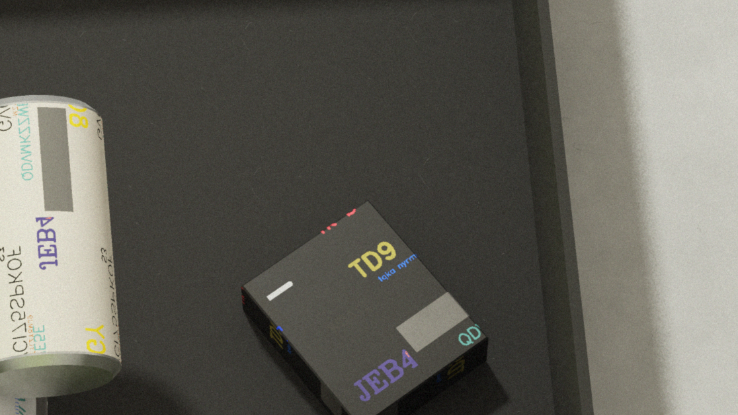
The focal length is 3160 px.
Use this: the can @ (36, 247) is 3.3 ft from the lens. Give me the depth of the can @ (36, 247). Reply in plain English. 3.3 ft.
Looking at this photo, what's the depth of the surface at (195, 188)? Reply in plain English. The camera is 3.7 ft from the surface at (195, 188).
